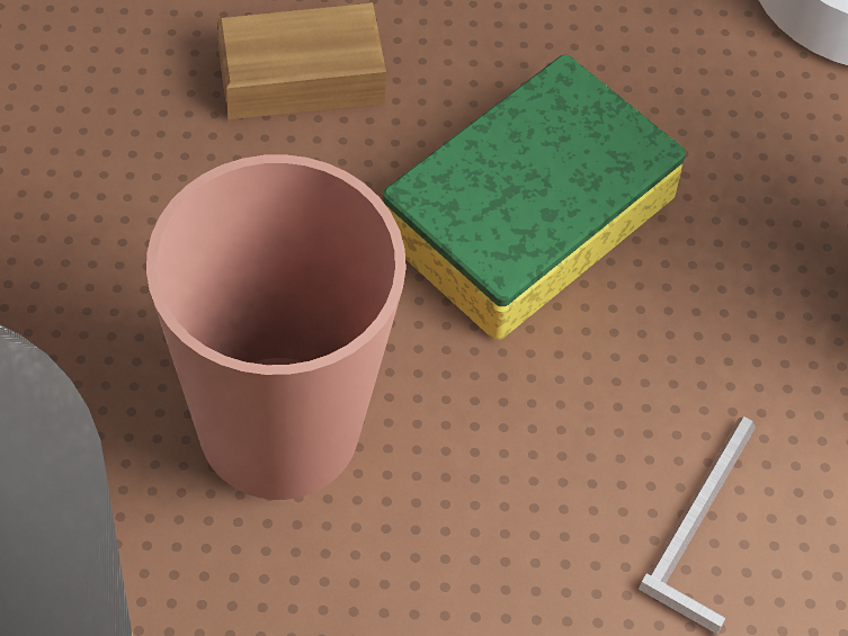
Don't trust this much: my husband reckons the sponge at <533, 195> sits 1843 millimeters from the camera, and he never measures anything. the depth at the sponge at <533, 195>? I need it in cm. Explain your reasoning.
Real span ≈ 9.2 cm
Edges: (426, 277), (633, 107)
Apparent span = √((633 − 426)² + (277 − 107)²) = 268 px
Focal length ≈ 2120 px
Depth = focal length × real span / apparent span = 2120 × 9.2 / 268 = 72.8 cm
